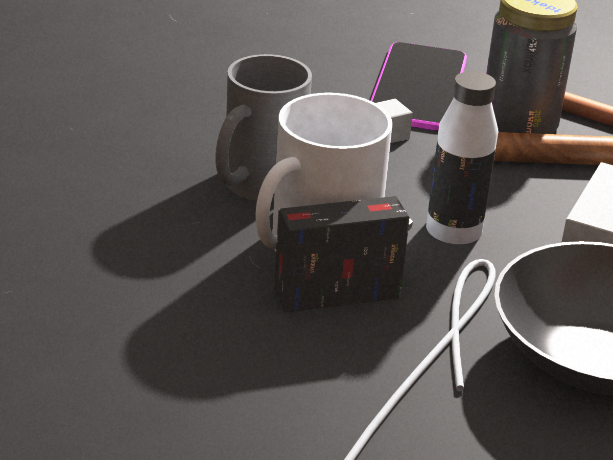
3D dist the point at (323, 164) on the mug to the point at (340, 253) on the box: 6 centimeters
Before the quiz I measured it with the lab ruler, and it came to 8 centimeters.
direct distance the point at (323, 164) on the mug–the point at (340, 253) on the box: 8 centimeters
